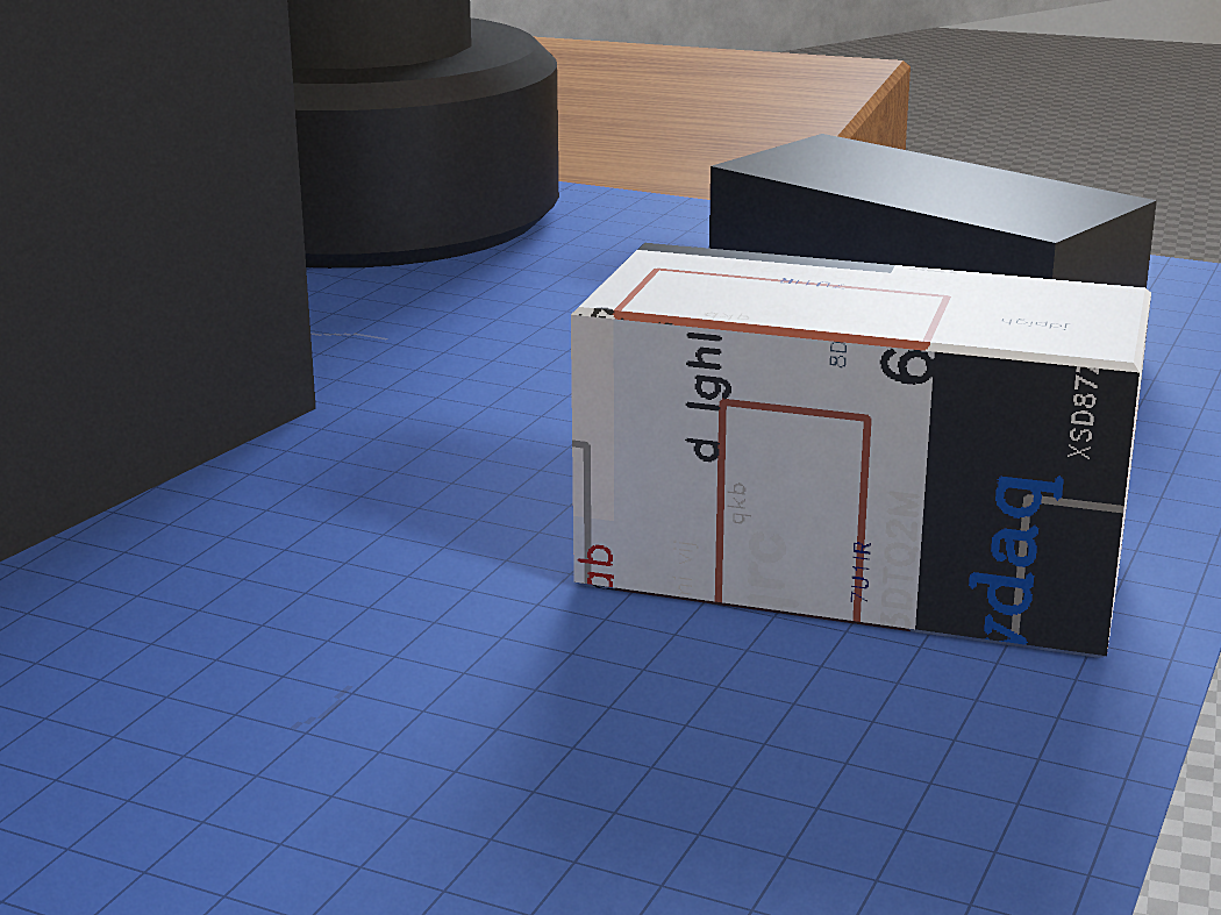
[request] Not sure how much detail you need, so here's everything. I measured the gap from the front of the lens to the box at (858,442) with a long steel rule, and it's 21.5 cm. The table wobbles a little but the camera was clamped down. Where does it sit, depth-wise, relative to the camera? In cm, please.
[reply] 21.5
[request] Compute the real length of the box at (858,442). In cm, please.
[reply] 6.5
